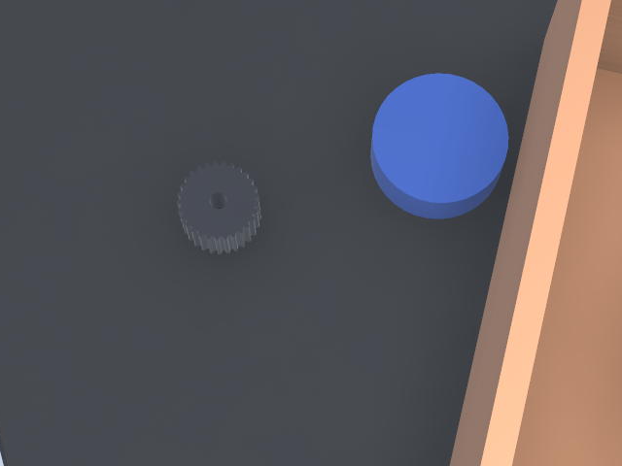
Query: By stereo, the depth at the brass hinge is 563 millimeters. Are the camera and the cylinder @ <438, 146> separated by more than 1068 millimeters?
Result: nope
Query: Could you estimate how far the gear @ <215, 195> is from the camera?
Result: The distance from the camera to the gear @ <215, 195> is 758 millimeters.
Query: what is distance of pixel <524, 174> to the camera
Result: Seen from the camera, pixel <524, 174> lies at a depth of 685 millimeters.
